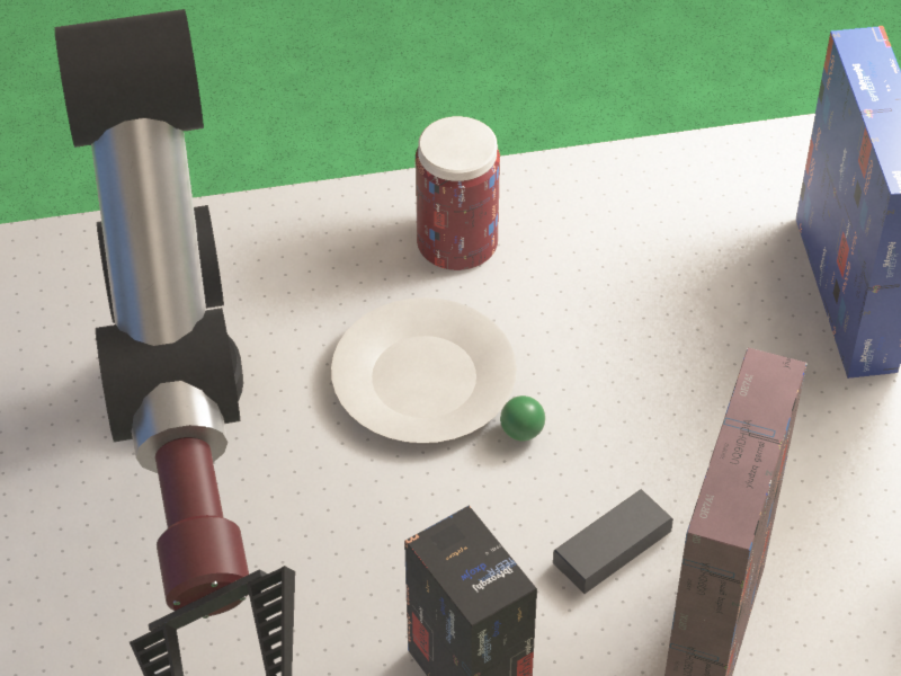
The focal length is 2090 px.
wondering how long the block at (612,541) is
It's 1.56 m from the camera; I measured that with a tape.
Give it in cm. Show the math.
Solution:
Depth = 156.0 cm, as given
Opposite edges: (565, 574), (659, 507)
Size in the image = √((659 − 565)² + (574 − 507)²) = 115 px
Physical size = depth × size in the image ÷ focal length = 156.0 × 115 ÷ 2090 = 8.6 cm
